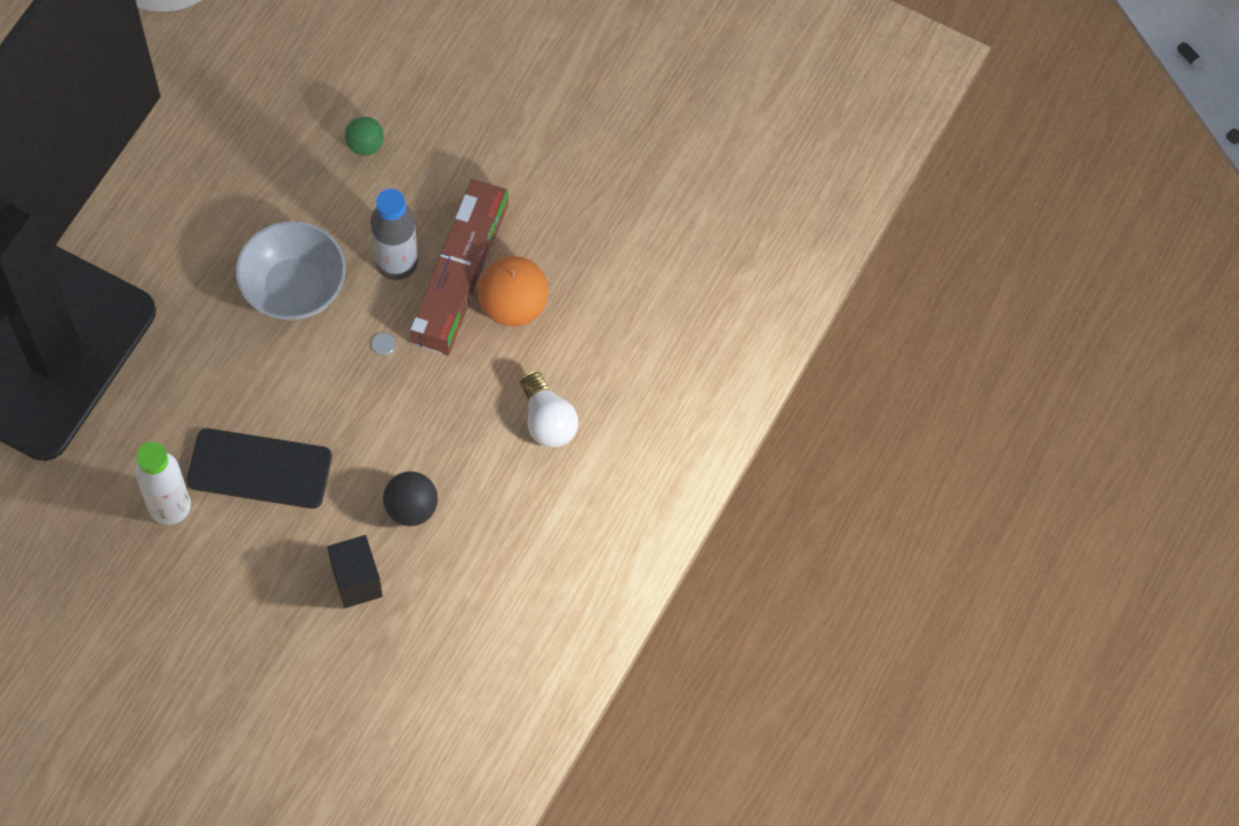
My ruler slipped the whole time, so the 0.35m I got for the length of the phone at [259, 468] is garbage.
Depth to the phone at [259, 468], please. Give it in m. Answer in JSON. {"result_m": 2.49}
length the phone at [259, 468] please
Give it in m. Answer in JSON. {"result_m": 0.14}
